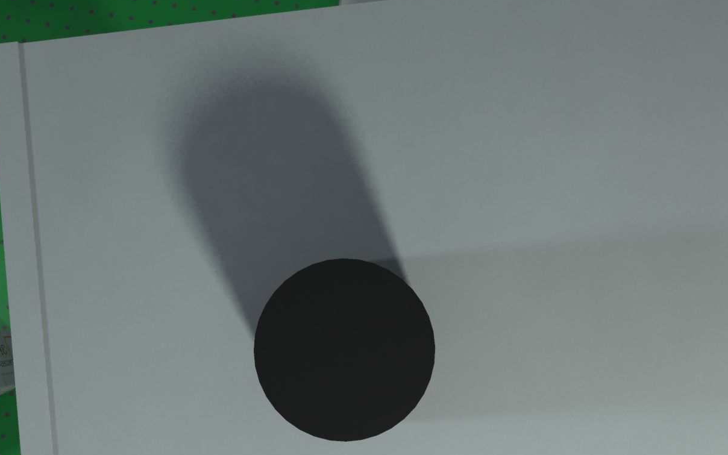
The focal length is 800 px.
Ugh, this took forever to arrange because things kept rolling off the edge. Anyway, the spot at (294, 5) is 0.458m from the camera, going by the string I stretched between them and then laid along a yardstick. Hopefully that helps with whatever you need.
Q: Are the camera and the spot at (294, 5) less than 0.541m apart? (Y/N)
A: Y.
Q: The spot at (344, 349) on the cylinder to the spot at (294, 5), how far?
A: 0.333m.
